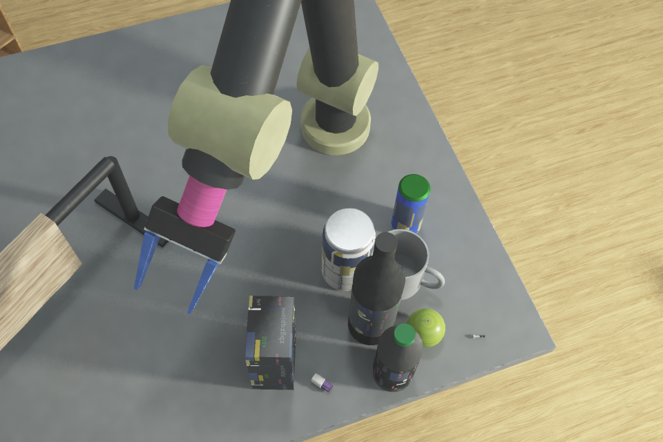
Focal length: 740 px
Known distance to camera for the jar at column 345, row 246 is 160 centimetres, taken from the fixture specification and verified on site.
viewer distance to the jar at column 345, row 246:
160 centimetres
